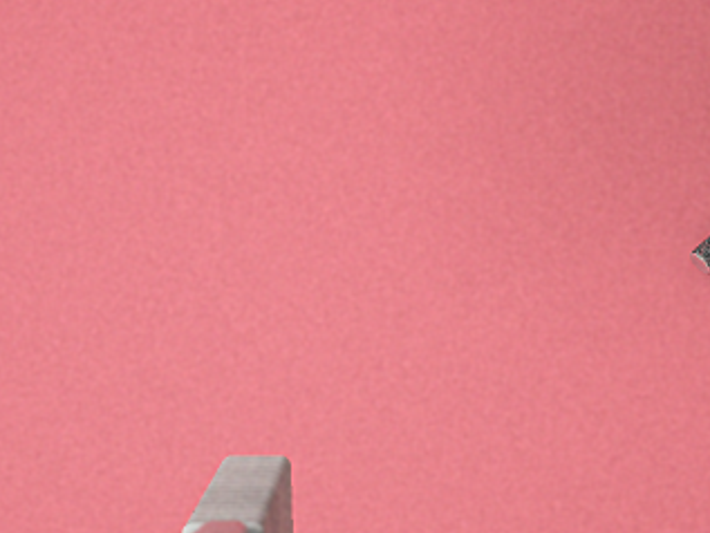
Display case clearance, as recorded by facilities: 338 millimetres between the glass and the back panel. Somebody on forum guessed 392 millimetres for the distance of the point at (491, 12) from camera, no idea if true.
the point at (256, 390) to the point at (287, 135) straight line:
80 millimetres
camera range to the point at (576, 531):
256 millimetres
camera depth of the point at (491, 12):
308 millimetres
